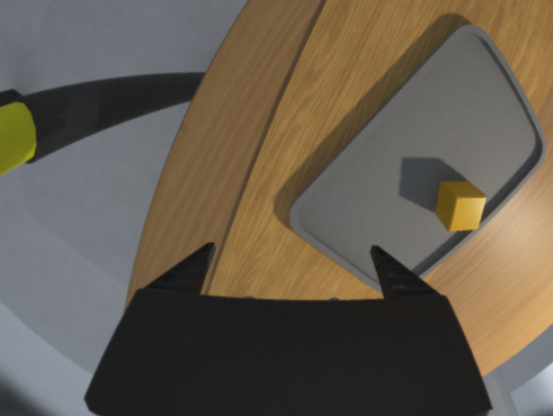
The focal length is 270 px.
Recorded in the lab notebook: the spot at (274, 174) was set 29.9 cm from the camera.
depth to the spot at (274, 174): 29.9 cm
